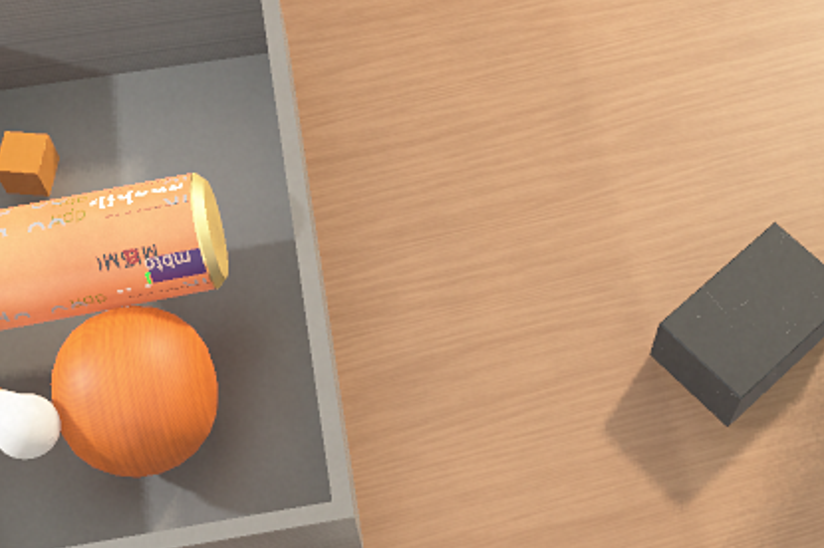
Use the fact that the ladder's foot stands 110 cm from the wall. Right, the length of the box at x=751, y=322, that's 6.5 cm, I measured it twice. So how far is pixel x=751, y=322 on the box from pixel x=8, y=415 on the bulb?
24.7 cm
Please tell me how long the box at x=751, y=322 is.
6.5 cm
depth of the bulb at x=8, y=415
41.3 cm
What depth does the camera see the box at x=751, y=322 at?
46.3 cm
